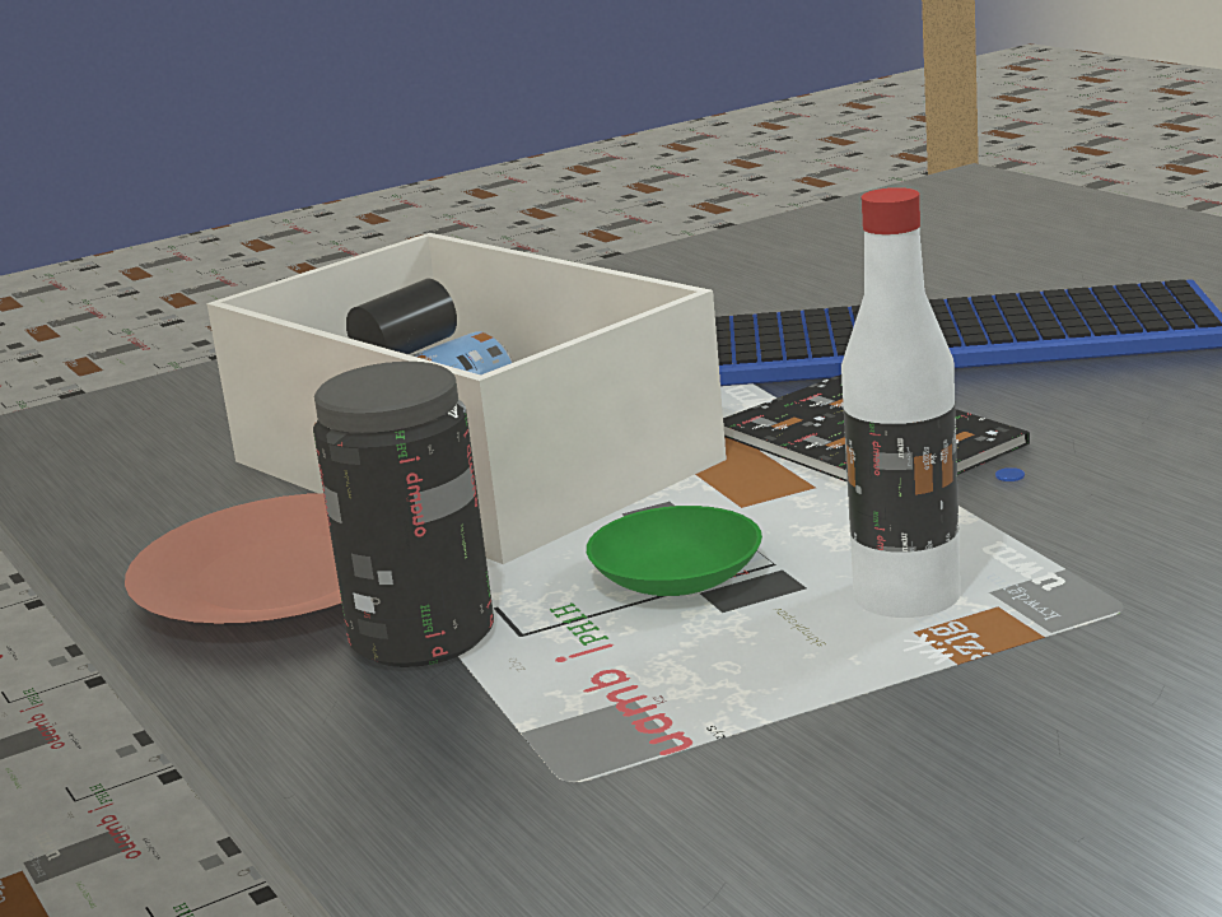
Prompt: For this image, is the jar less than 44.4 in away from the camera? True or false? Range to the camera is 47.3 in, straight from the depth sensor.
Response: false

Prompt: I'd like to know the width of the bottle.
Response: 2.7 in

